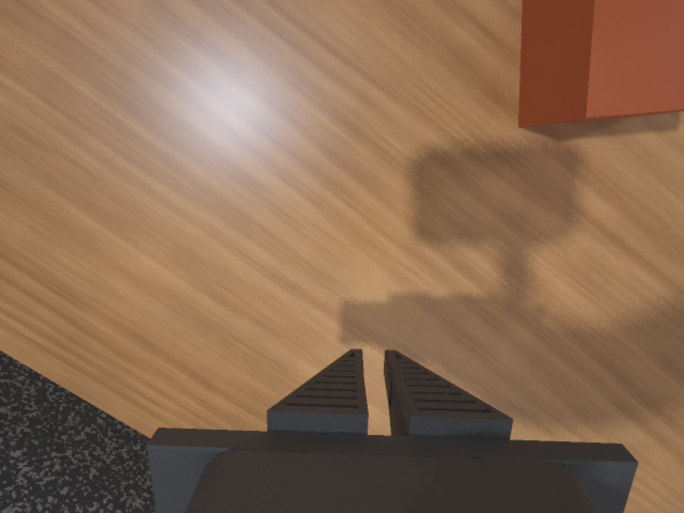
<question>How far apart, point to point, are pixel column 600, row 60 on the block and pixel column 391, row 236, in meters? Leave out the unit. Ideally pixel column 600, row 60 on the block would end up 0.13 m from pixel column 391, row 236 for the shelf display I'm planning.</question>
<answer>0.1</answer>
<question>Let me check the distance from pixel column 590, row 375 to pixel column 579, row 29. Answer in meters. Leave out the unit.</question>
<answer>0.17</answer>
